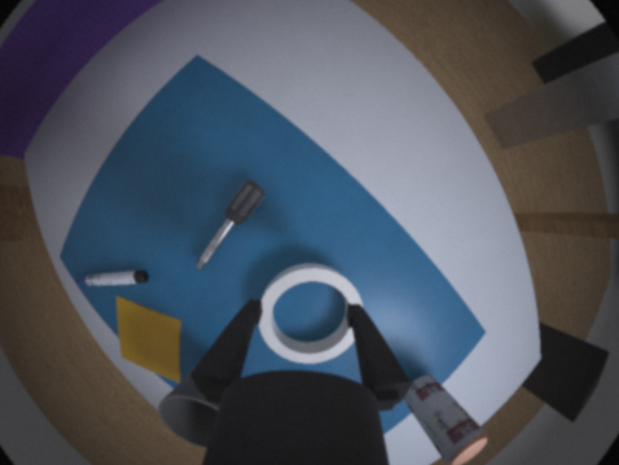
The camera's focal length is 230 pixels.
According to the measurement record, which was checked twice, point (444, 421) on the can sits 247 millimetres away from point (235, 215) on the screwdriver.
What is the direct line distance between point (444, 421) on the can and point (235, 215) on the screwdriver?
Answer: 247 millimetres.
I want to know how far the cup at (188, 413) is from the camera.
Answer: 136 millimetres.
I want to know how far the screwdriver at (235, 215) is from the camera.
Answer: 158 millimetres.
